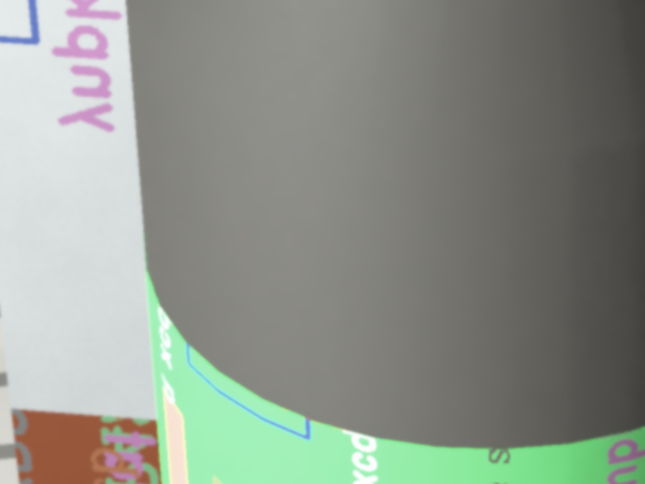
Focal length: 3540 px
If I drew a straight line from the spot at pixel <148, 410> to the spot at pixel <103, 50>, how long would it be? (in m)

0.065

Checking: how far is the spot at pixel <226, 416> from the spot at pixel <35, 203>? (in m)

0.152

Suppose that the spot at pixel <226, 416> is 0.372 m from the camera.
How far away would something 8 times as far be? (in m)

2.976

